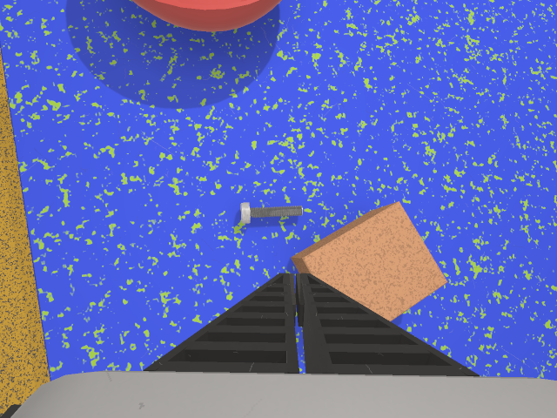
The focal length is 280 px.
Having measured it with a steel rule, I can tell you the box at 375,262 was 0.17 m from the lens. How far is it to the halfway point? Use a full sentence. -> It works out to 0.085 m.
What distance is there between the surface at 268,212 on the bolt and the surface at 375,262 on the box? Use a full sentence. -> Taking depth into account, the surface at 268,212 on the bolt and the surface at 375,262 on the box are 0.079 m apart.
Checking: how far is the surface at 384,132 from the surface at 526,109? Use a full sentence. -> The distance from the surface at 384,132 to the surface at 526,109 is 0.143 m.
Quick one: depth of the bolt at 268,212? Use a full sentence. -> The camera is separated from the bolt at 268,212 by 0.198 m.
